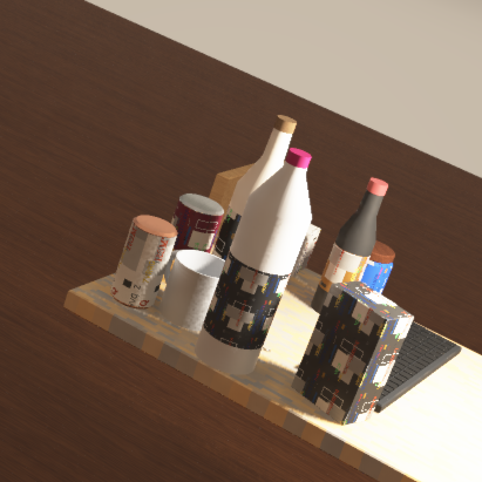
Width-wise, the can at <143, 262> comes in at 0.06m.
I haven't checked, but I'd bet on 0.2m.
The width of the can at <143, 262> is 0.06m.
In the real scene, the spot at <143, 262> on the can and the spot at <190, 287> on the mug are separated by 0.08m, point to point.
